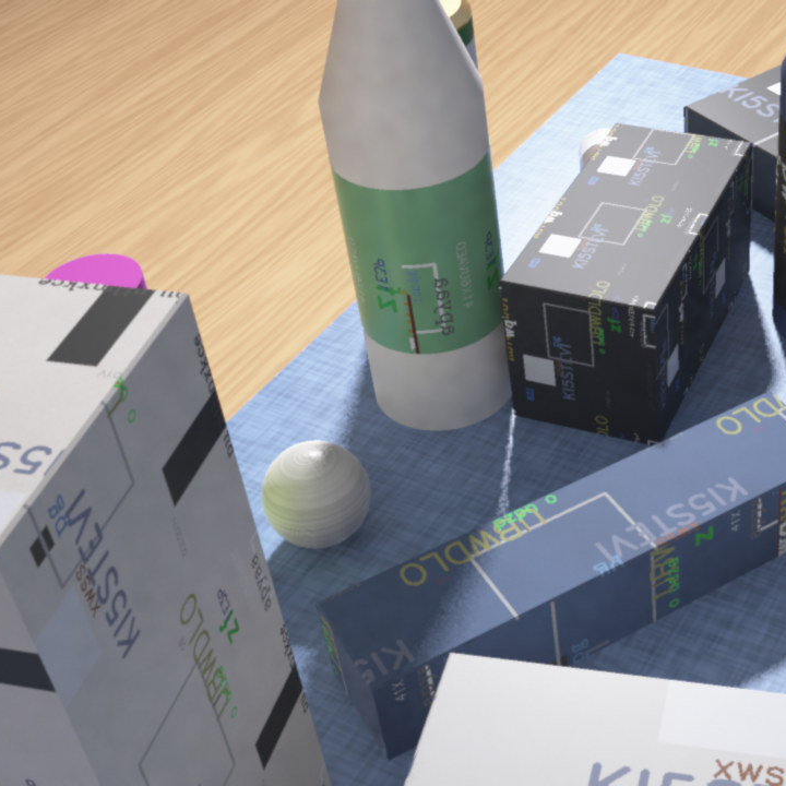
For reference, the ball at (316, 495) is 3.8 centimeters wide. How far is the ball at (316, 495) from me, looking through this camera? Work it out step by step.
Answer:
Physical size = 3.8 cm (your figure)
Opposite edges: (262, 494), (370, 494)
Size in pixels = 370 - 262 = 108 px
Focal length: about 1420 px
Distance = focal length * physical size / size in pixels = 1420 * 3.8 / 108 = 50.0 cm
